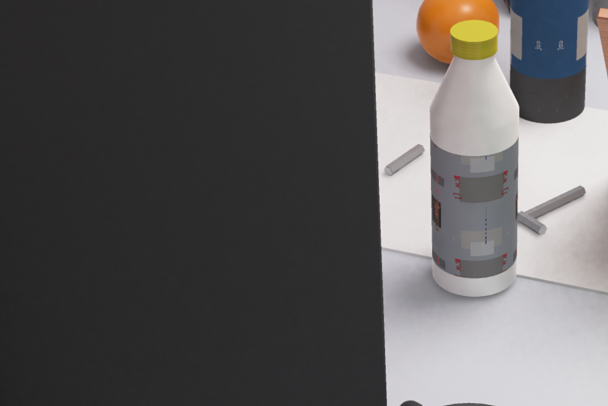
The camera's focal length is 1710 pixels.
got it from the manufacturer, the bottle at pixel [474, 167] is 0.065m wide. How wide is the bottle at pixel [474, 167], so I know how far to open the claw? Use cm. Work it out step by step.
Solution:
Actual size = 6.5 cm (from the question)
So the width is 6.5 cm.
